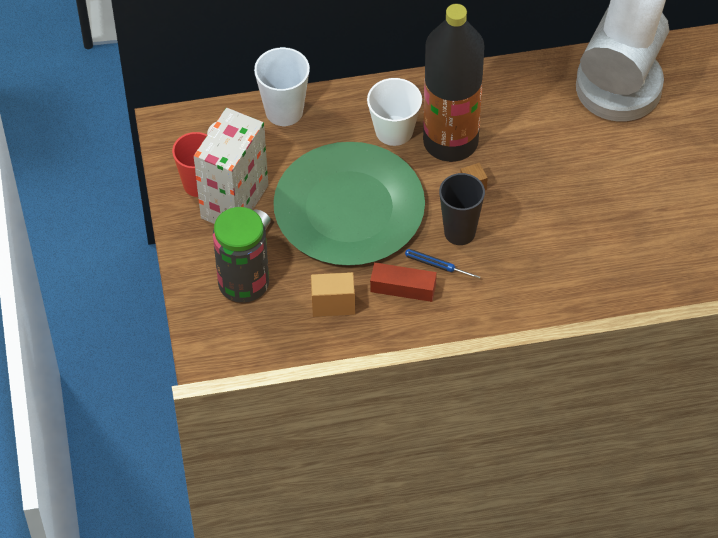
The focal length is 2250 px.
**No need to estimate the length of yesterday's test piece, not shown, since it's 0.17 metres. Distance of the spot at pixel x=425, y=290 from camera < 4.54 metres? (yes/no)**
yes

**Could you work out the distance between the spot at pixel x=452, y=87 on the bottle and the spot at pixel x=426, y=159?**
around 0.19 metres

